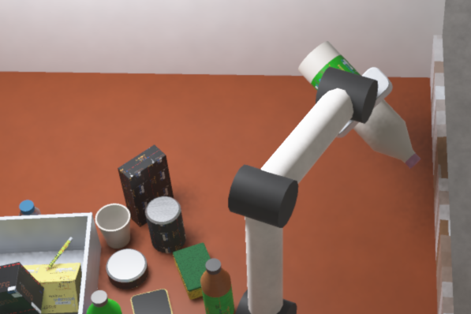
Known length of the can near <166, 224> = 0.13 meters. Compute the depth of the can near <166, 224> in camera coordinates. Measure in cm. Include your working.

True size ≈ 13.0 cm (given)
Edges: (160, 197), (171, 252)
Apparent size = √((171 − 160)² + (252 − 197)²) = 56 px
Focal length ≈ 1180 px
Depth = focal length × true size ÷ apparent size = 1180 × 13.0 ÷ 56 = 273.9 cm
